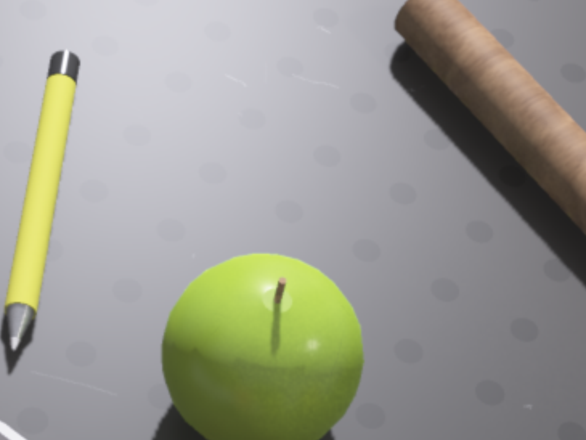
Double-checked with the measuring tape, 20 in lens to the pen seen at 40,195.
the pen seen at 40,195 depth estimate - 20 in.
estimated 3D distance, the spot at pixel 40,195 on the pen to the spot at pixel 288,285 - 3 in.
